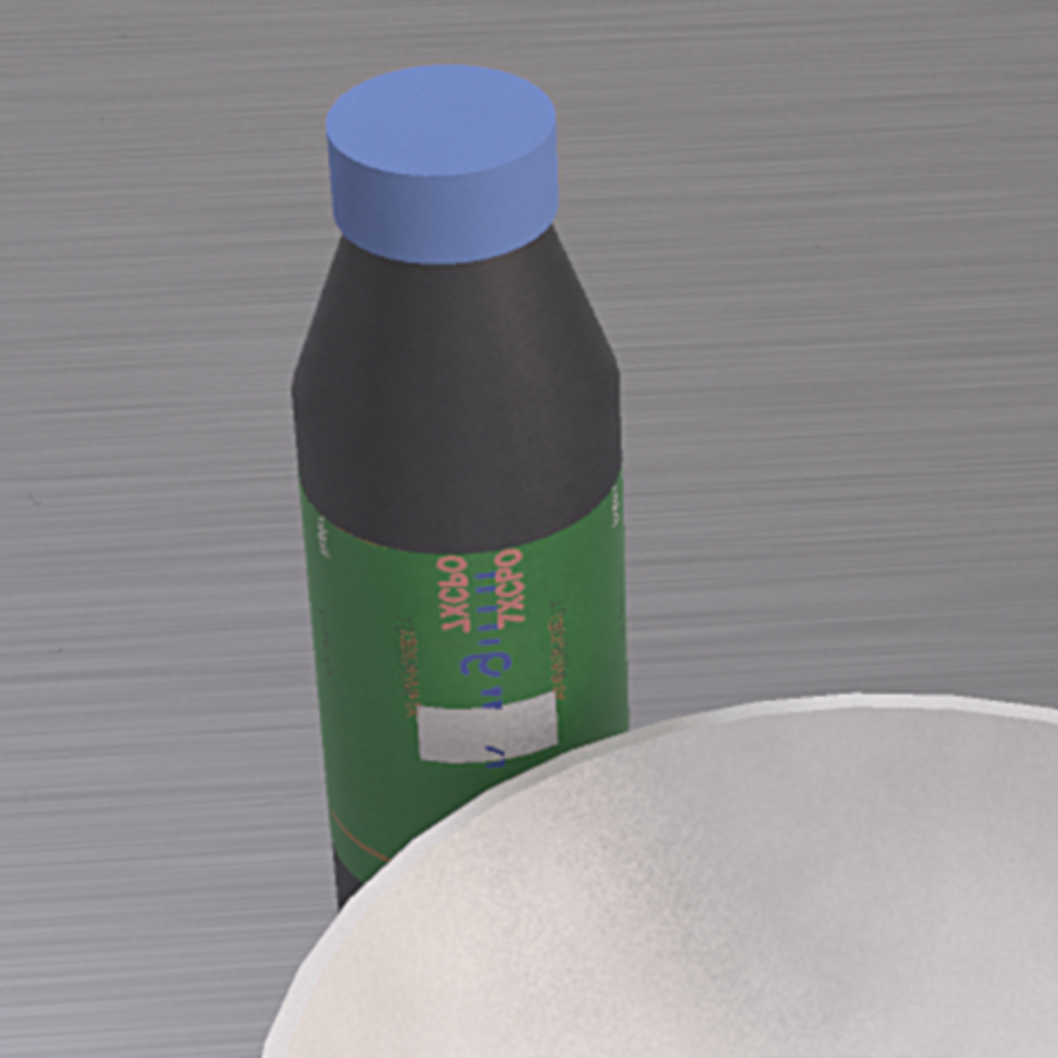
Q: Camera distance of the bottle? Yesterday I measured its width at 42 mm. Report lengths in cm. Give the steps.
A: Real size ≈ 4.2 cm (your figure)
Edges: (301, 495), (622, 469)
Apparent size = √((622 - 301)² + (495 - 469)²) = 322 px
Focal length ≈ 3460 px
Distance from the camera = focal length × real size / apparent size = 3460 × 4.2 / 322 = 45.1 cm
